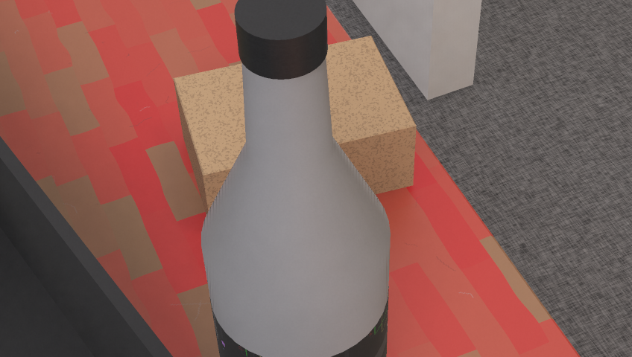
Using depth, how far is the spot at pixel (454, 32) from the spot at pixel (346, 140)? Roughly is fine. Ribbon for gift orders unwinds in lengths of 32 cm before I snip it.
Approx. 127 cm.

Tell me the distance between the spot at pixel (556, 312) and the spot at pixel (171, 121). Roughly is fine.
Approx. 106 cm.

